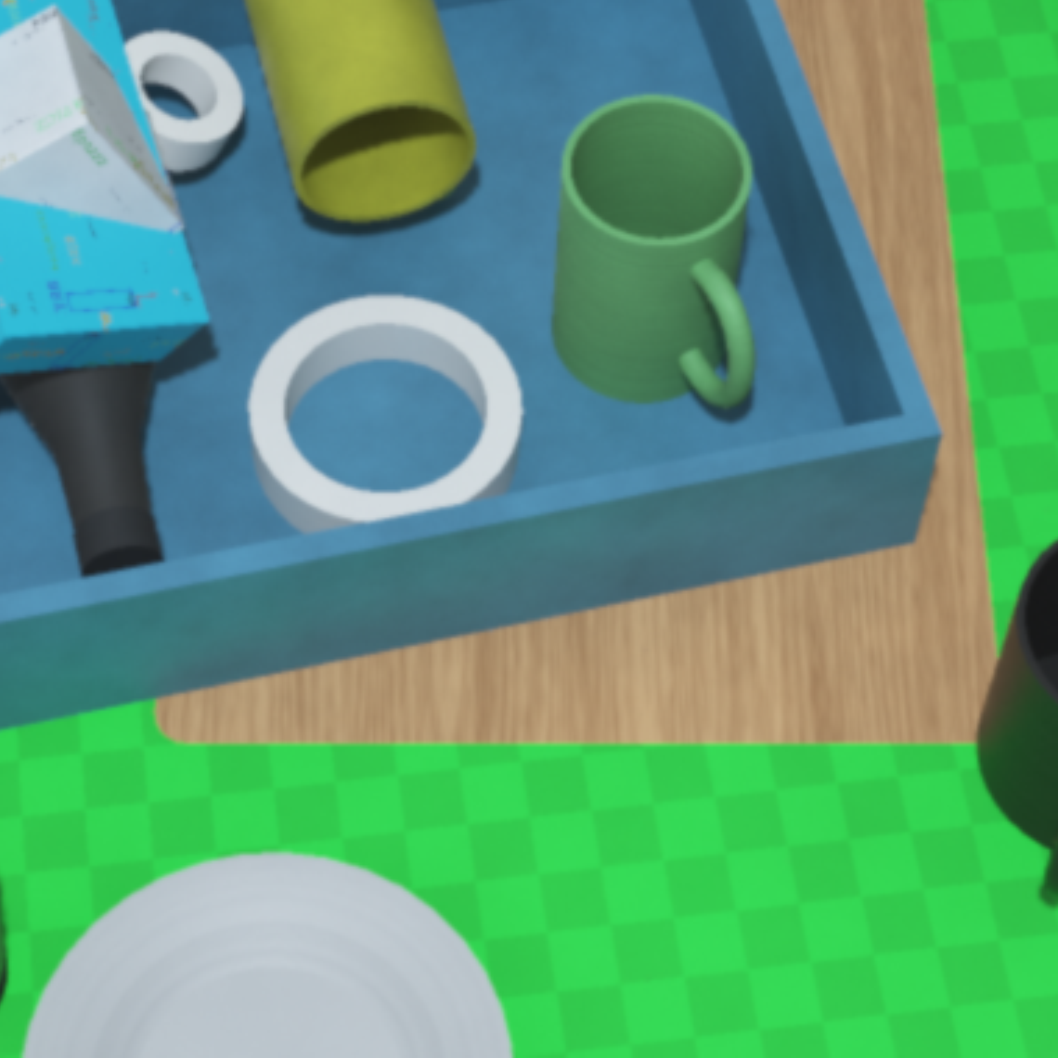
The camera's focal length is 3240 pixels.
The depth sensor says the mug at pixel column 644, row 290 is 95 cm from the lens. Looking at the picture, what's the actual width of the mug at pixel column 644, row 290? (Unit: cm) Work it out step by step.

Distance ≈ 95.0 cm (from the question)
Opposite edges: (558, 251), (739, 251)
Apparent span = 739 - 558 = 181 px
Actual span = distance · apparent span / focal length = 95.0 · 181 / 3240 = 5.3 cm
